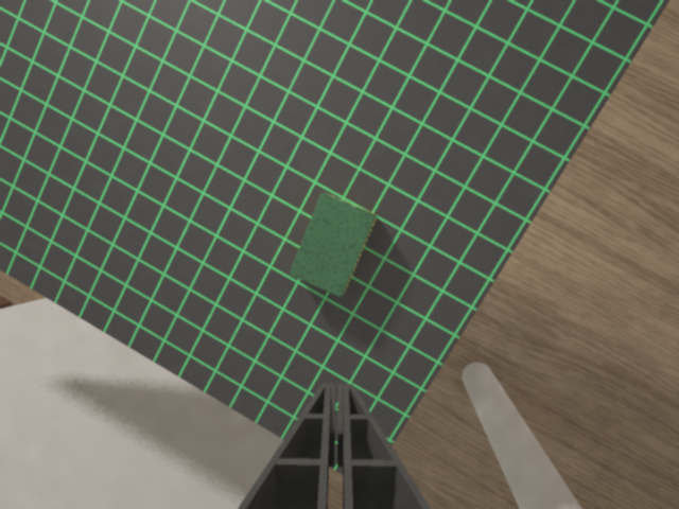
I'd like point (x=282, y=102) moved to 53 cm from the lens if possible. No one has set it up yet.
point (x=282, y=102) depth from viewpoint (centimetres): 45
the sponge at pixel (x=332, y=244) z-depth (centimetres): 42
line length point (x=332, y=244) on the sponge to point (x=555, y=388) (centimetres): 109
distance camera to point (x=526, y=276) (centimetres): 118
